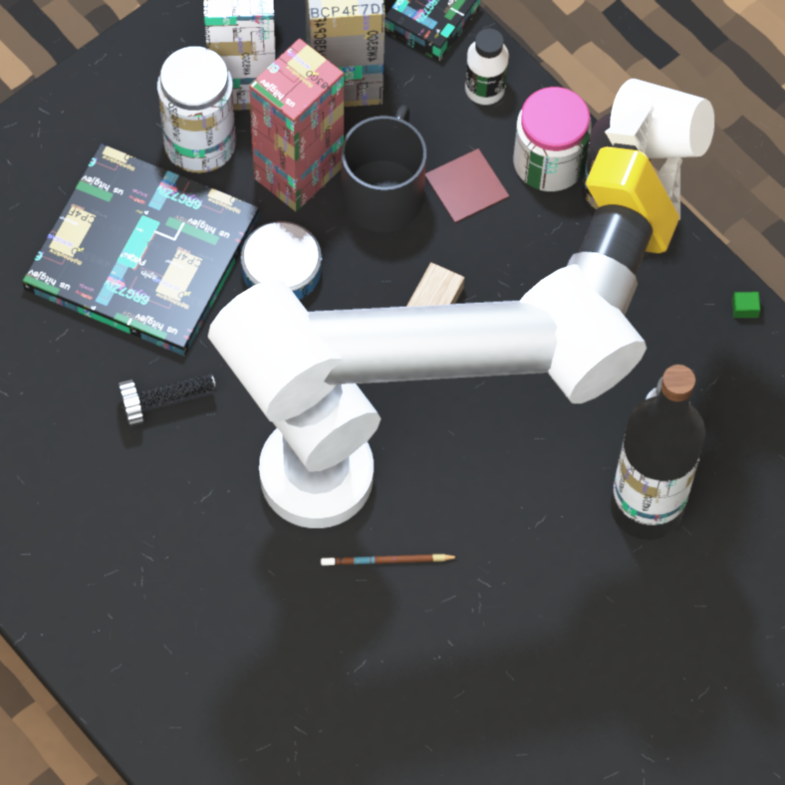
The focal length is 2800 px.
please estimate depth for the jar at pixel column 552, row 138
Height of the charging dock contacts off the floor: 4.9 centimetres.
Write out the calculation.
Real size ≈ 7.7 cm
Endpoints: (516, 133), (588, 144)
Apparent size = √((588 - 516)² + (144 - 133)²) = 73 px
Distance from the camera = focal length · real size / apparent size = 2800 · 7.7 / 73 = 295.3 cm
